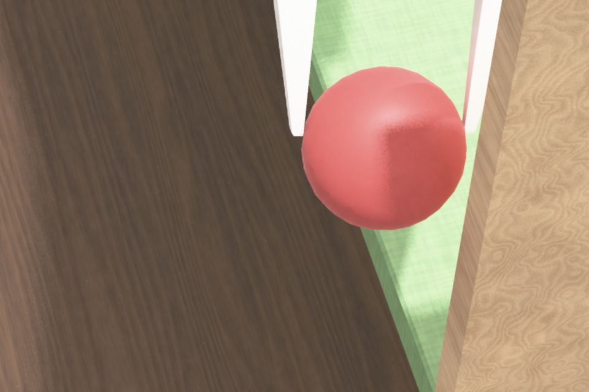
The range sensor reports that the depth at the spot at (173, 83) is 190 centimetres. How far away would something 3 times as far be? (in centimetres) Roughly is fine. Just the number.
570

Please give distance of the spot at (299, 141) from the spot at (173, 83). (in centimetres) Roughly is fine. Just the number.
12

